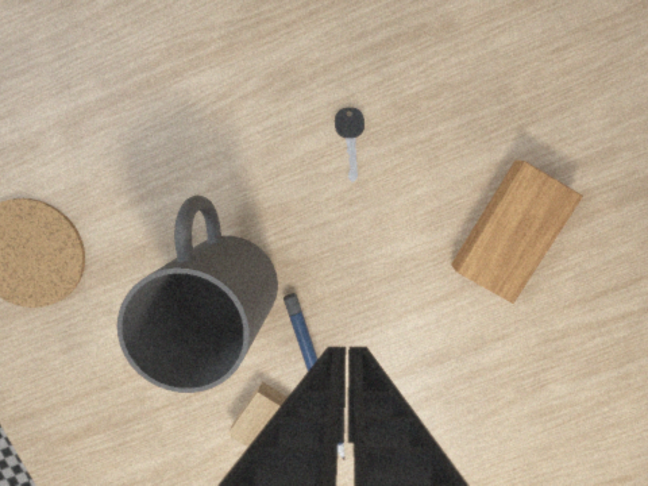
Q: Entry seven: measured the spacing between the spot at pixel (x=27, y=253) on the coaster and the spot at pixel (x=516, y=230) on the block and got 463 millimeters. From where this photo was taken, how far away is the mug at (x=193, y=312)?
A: 519 millimeters
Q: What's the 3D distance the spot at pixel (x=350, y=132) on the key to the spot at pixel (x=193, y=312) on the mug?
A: 233 millimeters
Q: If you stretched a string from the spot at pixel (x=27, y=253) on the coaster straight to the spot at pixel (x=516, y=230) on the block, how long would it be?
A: 463 millimeters
